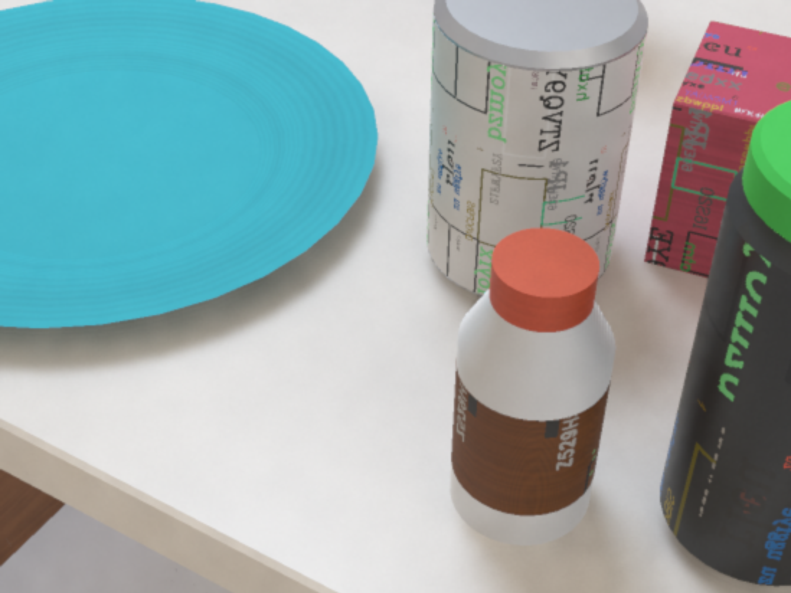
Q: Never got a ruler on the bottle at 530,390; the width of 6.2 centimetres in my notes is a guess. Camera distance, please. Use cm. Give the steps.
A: Actual size: about 4.5 cm
Opposite edges: (456, 381), (608, 392)
Size in pixels = sqrt((608 - 456)^2 + (392 - 381)^2) = 152 px
Focal length: about 1260 px
Distance = focal length * actual size / size in pixels = 1260 * 4.5 / 152 = 37.3 cm
